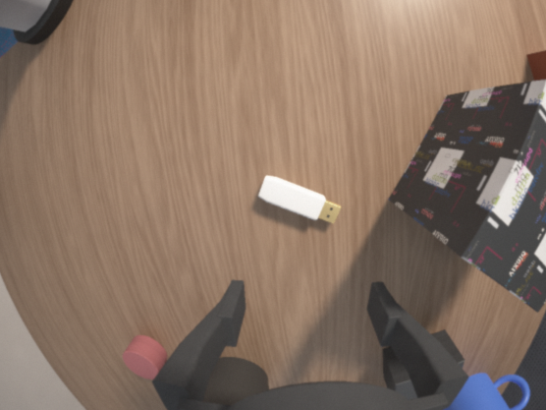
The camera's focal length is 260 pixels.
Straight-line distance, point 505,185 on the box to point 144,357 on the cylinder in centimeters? 28.4 cm
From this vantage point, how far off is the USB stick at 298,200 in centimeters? 16.3 cm
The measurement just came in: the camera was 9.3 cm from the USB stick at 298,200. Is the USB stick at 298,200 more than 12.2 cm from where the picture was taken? nope
